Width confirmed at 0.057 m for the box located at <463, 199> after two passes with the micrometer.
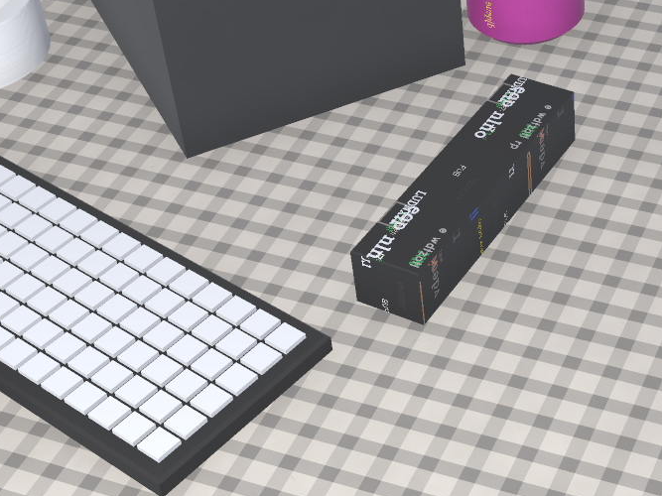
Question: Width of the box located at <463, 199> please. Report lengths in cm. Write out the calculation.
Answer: Physical size = 5.7 cm (from the question)
So the width is 5.7 cm.
